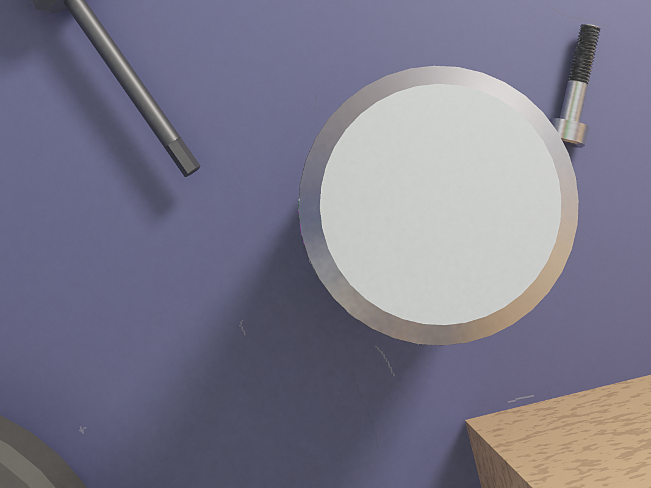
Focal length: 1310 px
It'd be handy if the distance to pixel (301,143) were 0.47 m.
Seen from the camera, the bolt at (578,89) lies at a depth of 0.37 m.
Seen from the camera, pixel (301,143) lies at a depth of 0.38 m.
